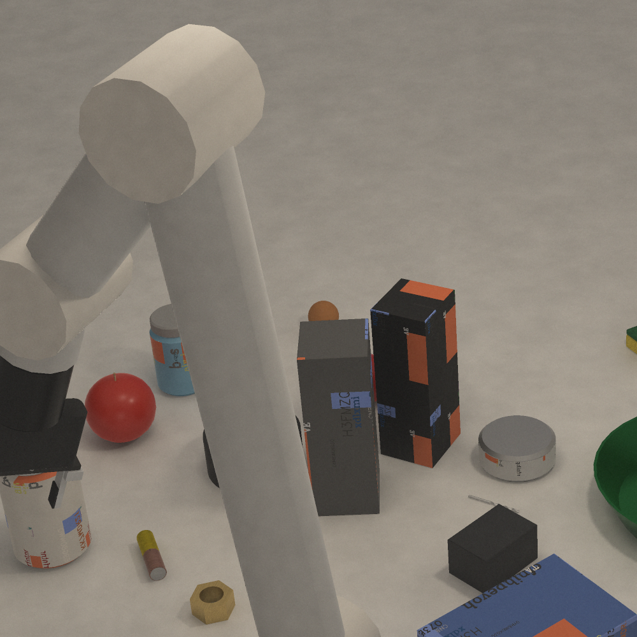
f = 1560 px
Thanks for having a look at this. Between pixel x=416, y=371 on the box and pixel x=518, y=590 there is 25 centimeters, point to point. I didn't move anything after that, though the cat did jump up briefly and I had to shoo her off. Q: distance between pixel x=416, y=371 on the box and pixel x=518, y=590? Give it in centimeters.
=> It's 25 centimeters.
